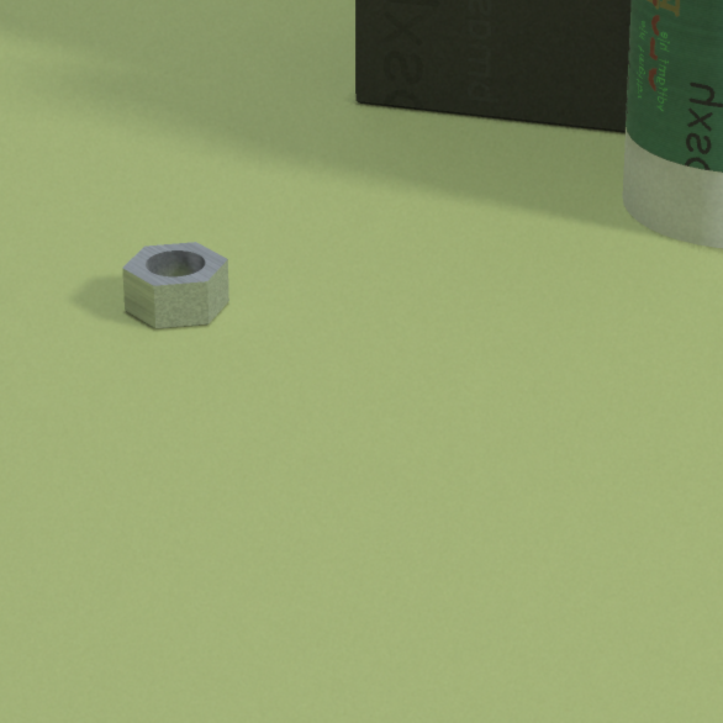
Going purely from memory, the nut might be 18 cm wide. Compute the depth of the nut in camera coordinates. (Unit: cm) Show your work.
Actual size: about 1.8 cm
Edges: (123, 289), (228, 281)
Size in pixels = sqrt((228 - 123)^2 + (289 - 281)^2) = 105 px
Focal length: about 2390 px
Distance = focal length * actual size / size in pixels = 2390 * 1.8 / 105 = 41.0 cm
